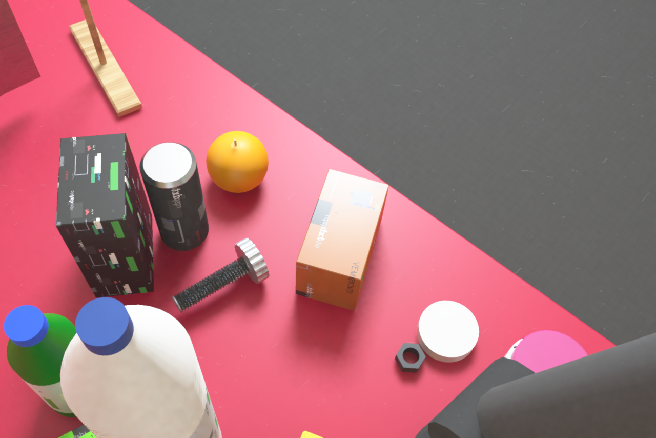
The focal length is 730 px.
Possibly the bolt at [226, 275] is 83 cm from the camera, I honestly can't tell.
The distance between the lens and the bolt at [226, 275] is 74.5 cm.
